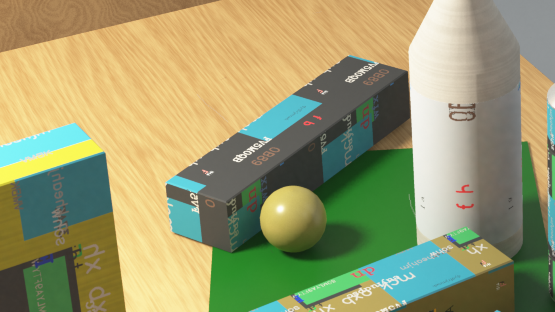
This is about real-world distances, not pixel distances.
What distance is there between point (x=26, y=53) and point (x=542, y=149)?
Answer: 0.398 m
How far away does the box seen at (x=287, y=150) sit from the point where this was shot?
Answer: 1.305 m
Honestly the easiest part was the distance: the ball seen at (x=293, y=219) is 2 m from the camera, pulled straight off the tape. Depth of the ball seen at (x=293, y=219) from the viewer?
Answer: 2 m
